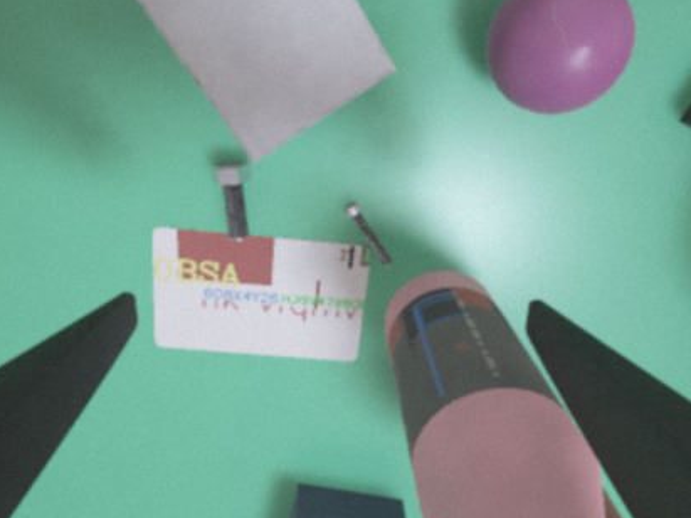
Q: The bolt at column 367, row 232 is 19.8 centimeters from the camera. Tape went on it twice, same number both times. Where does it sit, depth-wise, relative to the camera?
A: The depth is 19.8 centimeters.
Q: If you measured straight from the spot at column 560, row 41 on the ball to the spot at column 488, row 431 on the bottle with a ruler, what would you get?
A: Straight line: 10.5 centimeters.
